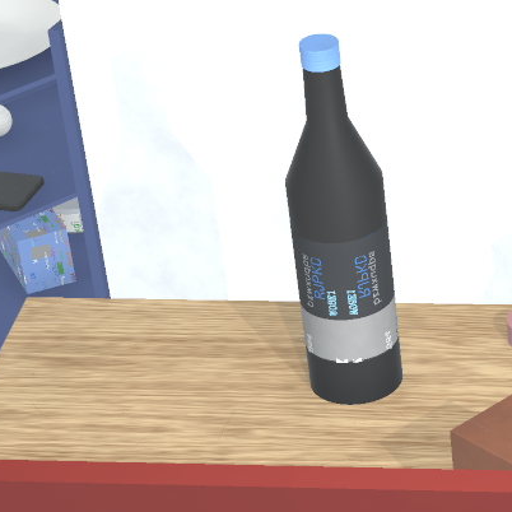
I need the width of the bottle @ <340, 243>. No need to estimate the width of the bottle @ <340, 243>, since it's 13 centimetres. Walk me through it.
Actual size ≈ 13.0 cm, as given
There's nothing to calculate: the width is 13.0 cm.
